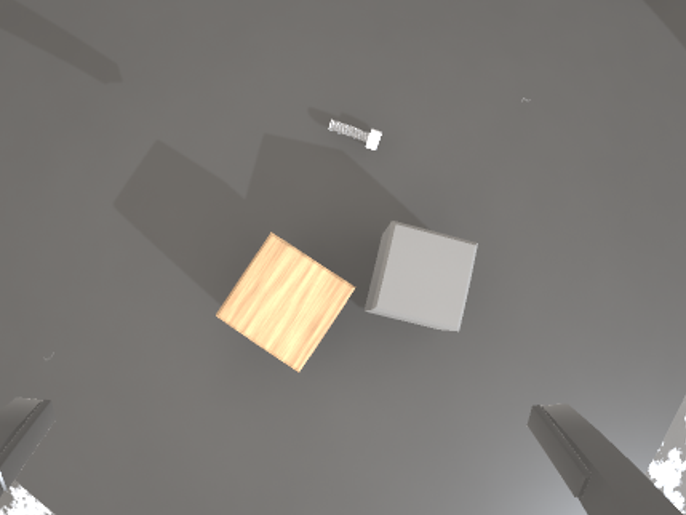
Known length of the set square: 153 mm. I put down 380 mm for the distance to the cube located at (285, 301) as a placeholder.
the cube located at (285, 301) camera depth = 163 mm.
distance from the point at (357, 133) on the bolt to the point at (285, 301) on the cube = 81 mm.
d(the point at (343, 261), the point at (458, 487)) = 108 mm.
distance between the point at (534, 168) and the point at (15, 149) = 247 mm.
